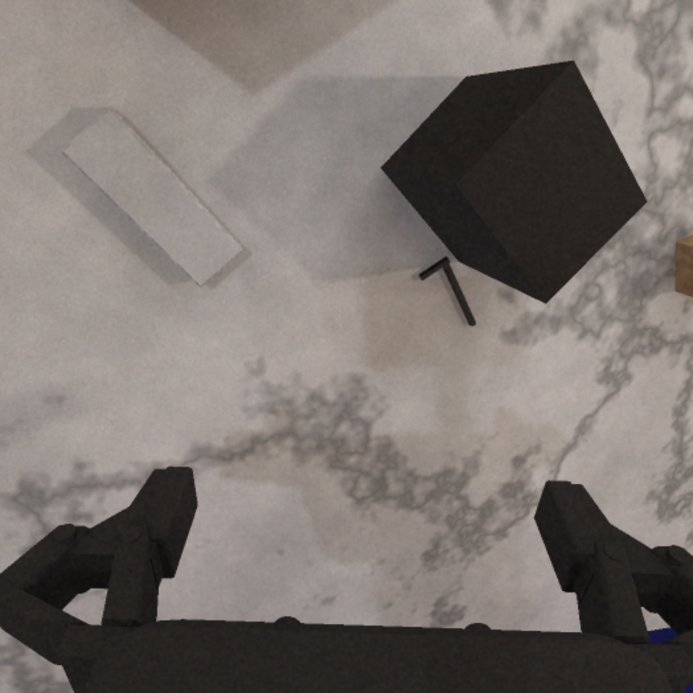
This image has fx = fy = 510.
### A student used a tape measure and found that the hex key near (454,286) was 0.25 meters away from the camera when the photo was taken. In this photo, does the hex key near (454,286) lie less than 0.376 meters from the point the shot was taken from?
yes

